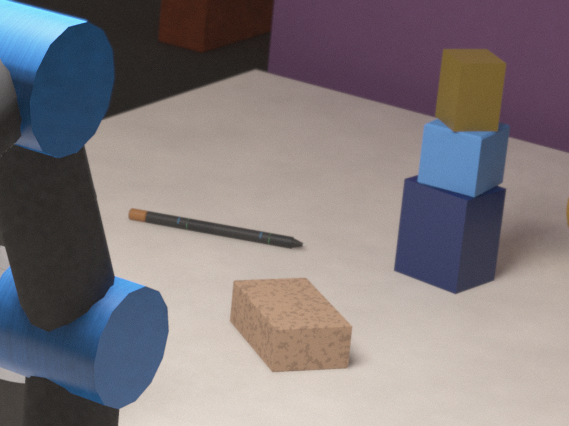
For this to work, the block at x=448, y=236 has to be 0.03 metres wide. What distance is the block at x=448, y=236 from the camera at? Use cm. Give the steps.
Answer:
Actual size: about 6.7 cm
Edge pixels: (398, 229), (498, 242)
Size in pixels = sqrt((498 - 398)^2 + (242 - 229)^2) = 101 px
Focal length: about 2390 px
Distance = focal length * actual size / size in pixels = 2390 * 6.7 / 101 = 158.5 cm
